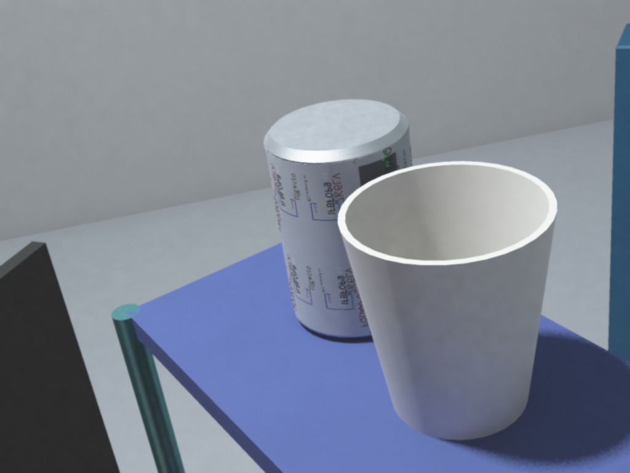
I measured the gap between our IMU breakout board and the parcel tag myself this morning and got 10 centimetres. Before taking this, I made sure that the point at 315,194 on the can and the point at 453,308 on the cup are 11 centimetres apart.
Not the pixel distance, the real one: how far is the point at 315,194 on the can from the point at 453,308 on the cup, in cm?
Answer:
11 cm
